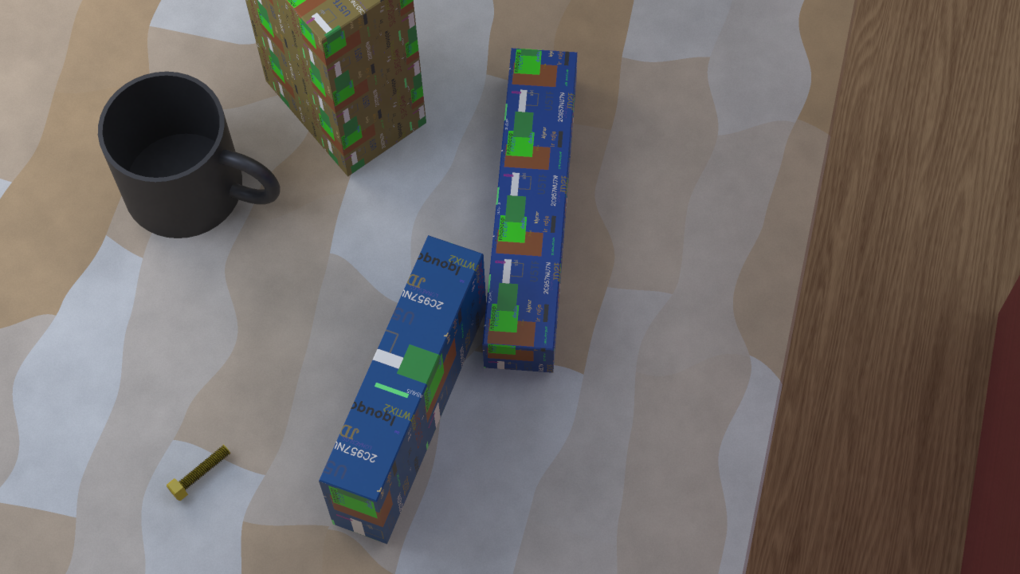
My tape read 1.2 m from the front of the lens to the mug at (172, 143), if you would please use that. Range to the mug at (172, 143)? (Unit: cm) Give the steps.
Depth: about 120.0 cm, as given
So the depth is 120.0 cm.
